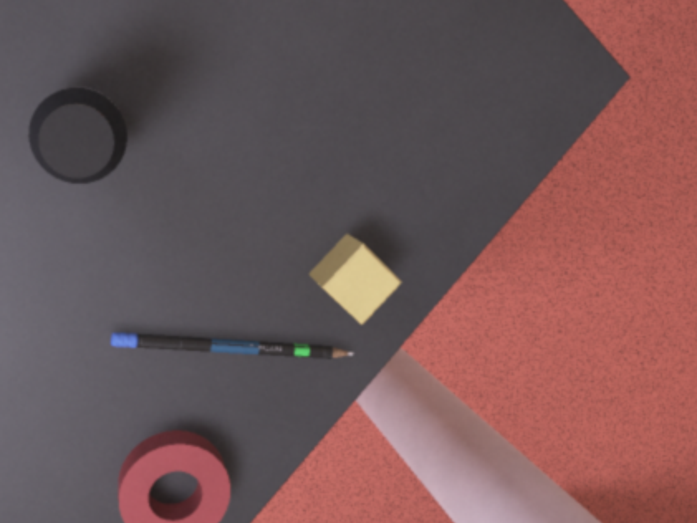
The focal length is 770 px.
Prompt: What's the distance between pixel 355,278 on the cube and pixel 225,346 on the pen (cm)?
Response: 8.7 centimetres

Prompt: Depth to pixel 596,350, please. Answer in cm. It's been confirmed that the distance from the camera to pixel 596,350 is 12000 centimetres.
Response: I think there's been a mix-up: it looks like 169 centimetres, not 12000 centimetres.

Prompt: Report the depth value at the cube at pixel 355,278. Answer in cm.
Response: 44 centimetres

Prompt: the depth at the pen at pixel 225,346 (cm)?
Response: 45.2 centimetres

